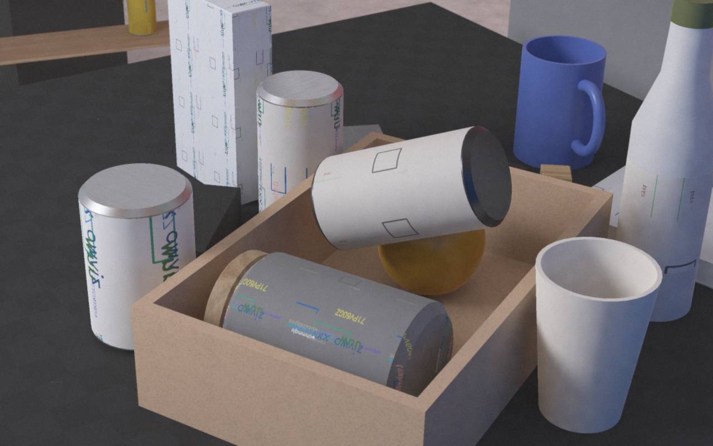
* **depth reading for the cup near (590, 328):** 71.2 cm.
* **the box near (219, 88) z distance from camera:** 97.7 cm.
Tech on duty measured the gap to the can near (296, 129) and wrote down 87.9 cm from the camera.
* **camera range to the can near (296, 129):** 87.9 cm.
